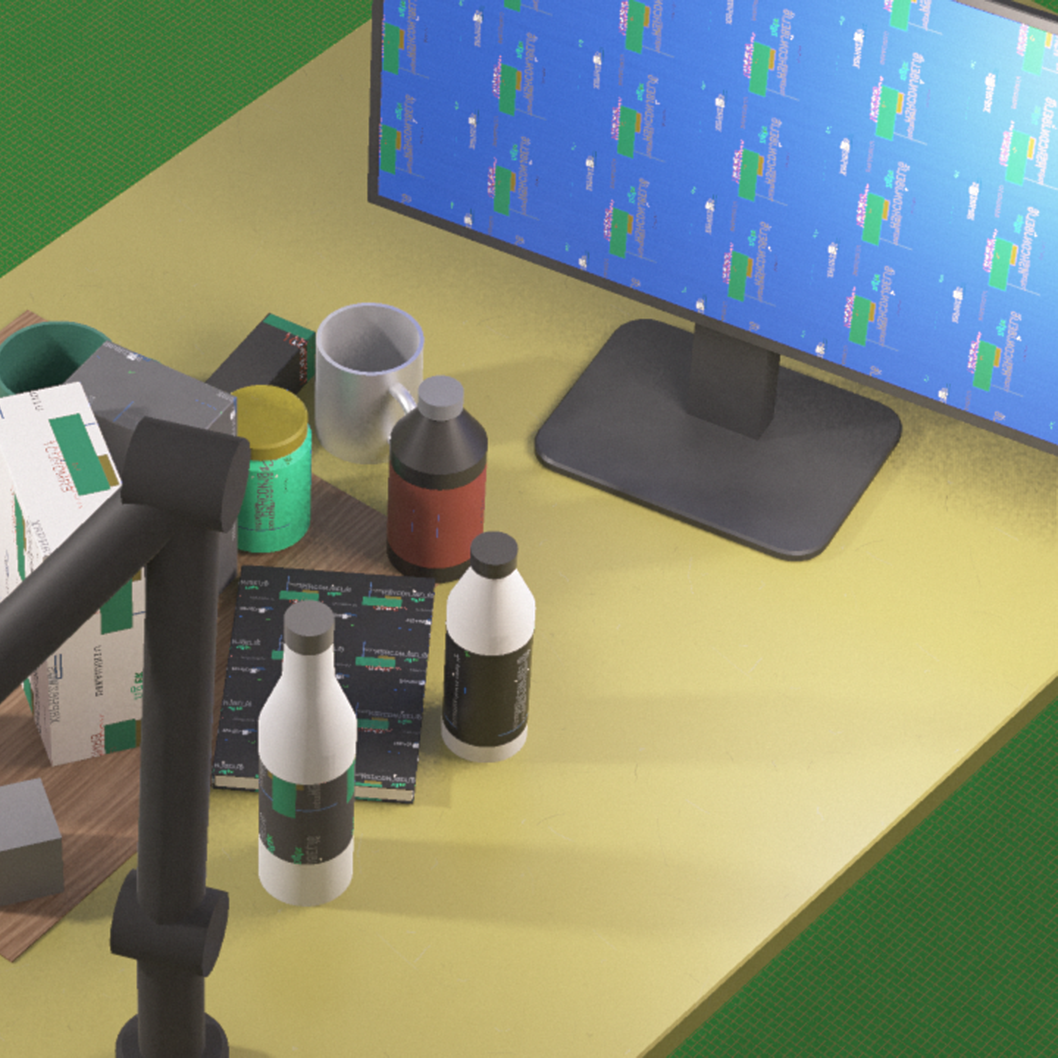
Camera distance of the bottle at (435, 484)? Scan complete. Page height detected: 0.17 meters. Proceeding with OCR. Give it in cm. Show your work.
Real size: about 6.4 cm
Edge pixels: (388, 476), (485, 481)
Apparent size = sqrt((485 - 388)^2 + (481 - 476)^2) = 97 px
Focal length: about 4470 px
Depth = focal length * real size / apparent size = 4470 * 6.4 / 97 = 294.9 cm
